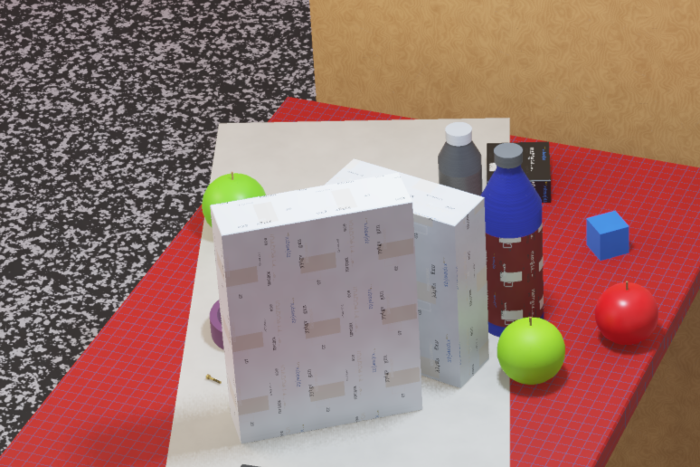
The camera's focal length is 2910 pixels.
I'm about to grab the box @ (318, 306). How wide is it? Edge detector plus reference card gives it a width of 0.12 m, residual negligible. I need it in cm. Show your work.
Physical size = 12.0 cm, as given
Answer: 12.0 cm
